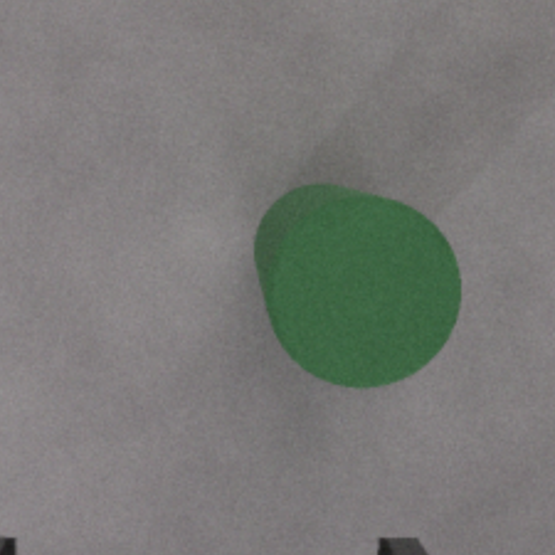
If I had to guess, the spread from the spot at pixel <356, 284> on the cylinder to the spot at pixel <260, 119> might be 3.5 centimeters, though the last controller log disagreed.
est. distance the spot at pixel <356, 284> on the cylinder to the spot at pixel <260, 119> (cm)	8.3
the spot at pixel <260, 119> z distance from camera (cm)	22.7
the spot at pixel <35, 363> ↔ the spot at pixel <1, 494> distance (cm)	3.9
